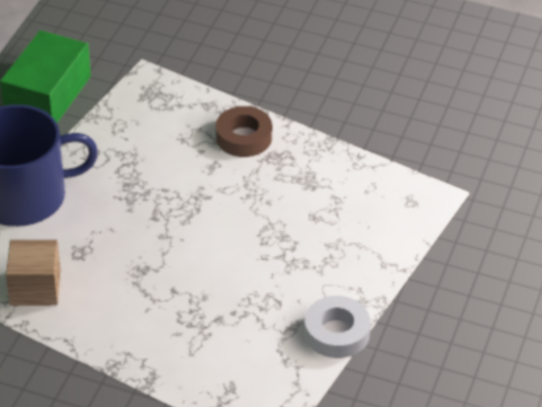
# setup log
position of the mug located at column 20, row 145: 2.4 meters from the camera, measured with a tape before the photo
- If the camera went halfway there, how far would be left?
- 1.2 meters
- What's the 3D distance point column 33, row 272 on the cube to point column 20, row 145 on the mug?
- about 0.26 meters
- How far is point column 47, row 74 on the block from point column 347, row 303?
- about 0.58 meters
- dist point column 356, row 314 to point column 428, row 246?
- about 0.18 meters
